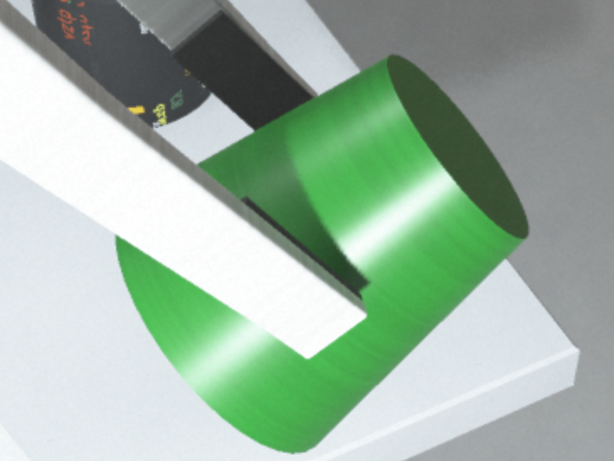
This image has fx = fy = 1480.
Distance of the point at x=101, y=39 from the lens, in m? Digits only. 0.695
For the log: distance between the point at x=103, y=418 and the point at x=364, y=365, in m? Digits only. 0.289
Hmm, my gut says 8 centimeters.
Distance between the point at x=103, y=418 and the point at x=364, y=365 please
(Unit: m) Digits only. 0.289
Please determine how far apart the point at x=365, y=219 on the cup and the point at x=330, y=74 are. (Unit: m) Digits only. 0.436
